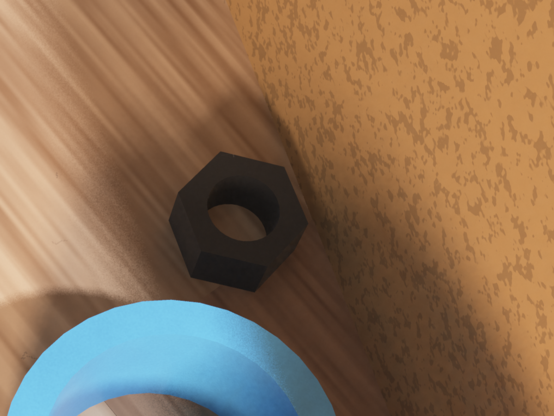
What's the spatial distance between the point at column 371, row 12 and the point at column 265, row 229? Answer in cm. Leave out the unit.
10.1
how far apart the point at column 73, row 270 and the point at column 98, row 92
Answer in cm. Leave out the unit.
7
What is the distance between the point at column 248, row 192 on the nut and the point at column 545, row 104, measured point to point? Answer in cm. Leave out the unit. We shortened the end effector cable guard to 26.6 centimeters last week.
16.3
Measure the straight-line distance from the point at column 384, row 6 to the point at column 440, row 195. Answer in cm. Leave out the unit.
5.8
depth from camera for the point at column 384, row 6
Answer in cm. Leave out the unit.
42
